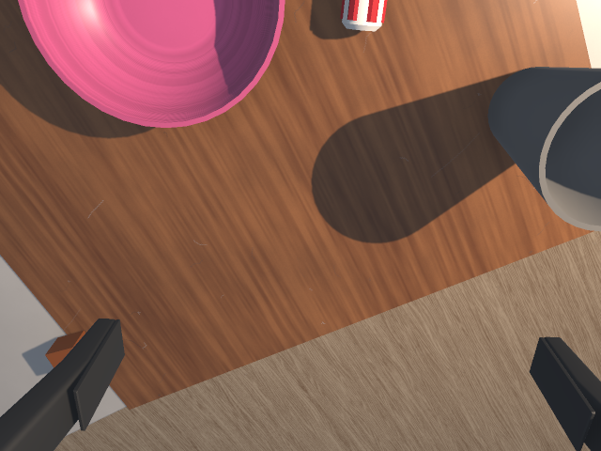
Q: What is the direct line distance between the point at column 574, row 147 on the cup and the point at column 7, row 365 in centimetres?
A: ~47 cm
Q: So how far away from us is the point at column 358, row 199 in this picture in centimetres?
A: ~35.3 cm
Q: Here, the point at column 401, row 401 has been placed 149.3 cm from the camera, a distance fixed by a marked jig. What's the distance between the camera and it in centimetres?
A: 149.3 cm
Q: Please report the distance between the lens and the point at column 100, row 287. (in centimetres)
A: ~38.9 cm
